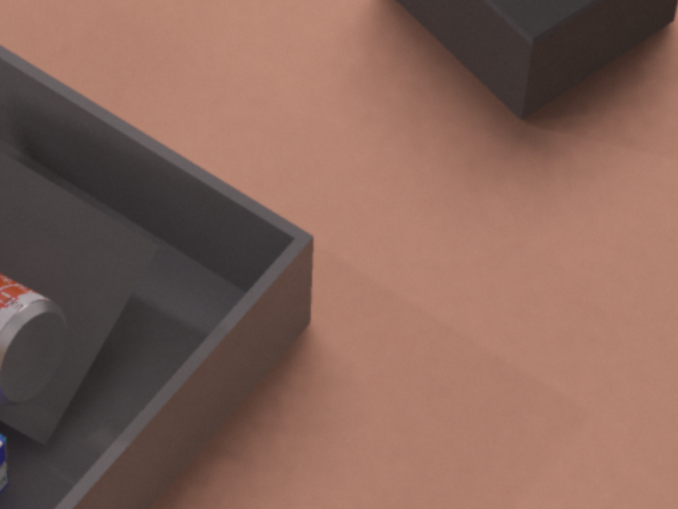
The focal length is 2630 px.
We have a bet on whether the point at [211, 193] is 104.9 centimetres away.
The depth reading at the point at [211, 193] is 123.7 centimetres.
